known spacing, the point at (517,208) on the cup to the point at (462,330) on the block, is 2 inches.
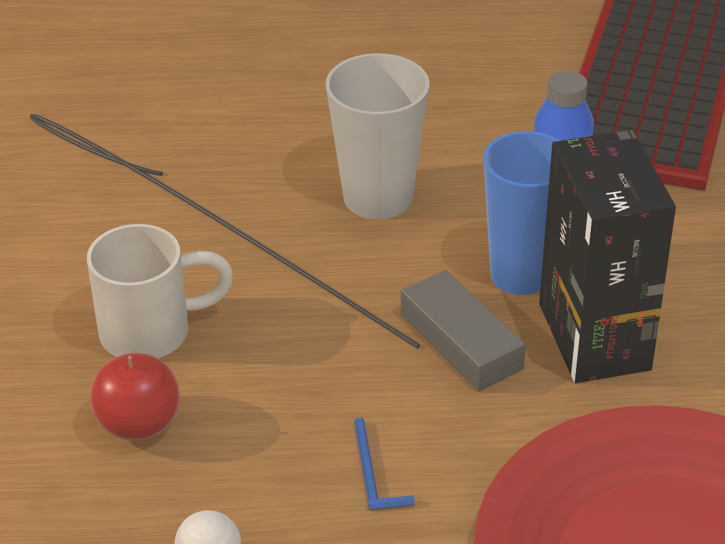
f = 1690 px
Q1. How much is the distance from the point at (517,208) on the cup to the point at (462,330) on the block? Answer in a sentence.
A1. I get 2 inches.

